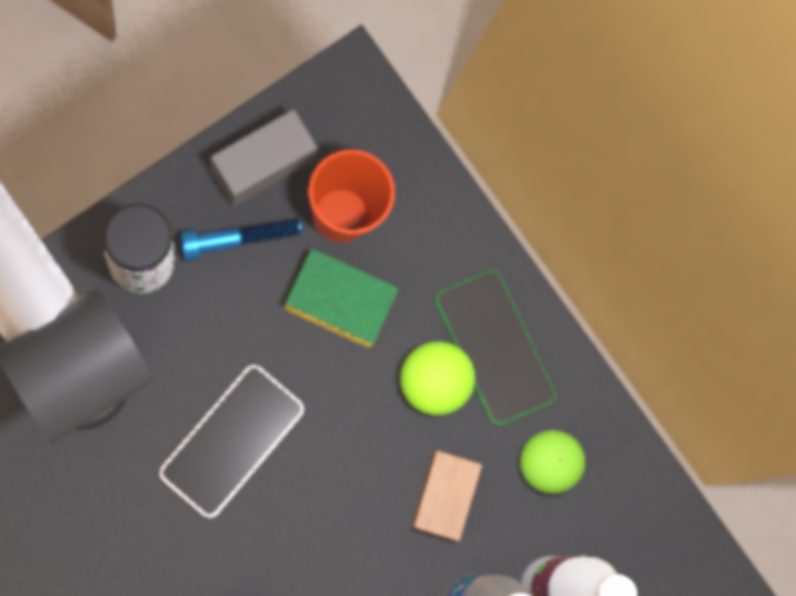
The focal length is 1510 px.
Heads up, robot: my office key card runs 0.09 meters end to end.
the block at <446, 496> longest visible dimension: 0.08 meters
